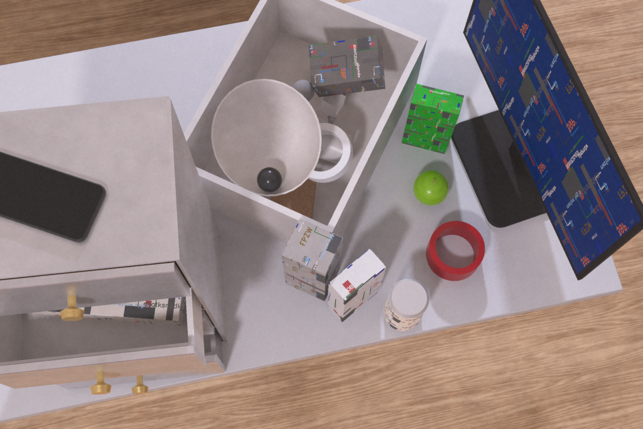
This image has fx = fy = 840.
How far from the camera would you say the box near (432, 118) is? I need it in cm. 146.2 centimeters.
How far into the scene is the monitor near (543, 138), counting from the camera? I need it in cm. 137.8 centimeters.
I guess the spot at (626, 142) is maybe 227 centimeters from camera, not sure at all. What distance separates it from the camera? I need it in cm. 240.4 centimeters.
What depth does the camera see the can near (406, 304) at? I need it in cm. 136.8 centimeters.
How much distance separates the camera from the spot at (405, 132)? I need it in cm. 154.5 centimeters.
